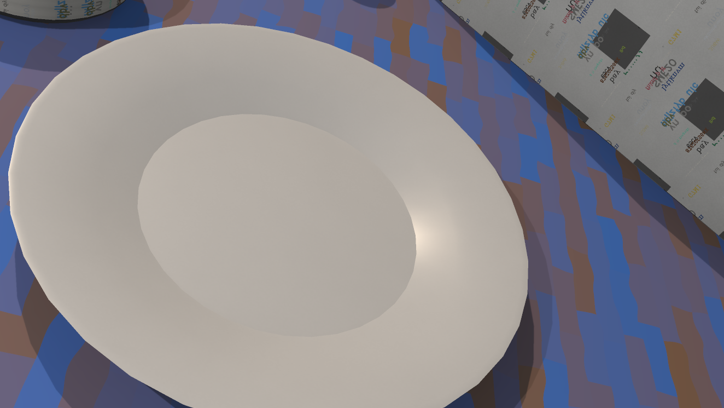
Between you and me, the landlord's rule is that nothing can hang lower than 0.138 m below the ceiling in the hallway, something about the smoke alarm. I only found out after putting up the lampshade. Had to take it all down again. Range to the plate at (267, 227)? 0.28 m
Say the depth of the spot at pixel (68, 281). 0.222 m
